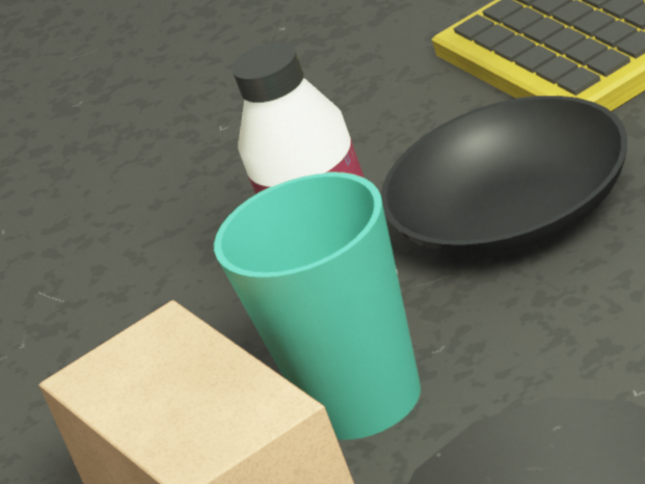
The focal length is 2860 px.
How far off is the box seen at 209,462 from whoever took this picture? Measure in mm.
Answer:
1144
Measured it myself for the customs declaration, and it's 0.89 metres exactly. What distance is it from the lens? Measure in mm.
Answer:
890
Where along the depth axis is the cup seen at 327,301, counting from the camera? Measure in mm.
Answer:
936
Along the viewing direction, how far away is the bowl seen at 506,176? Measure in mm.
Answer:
1077
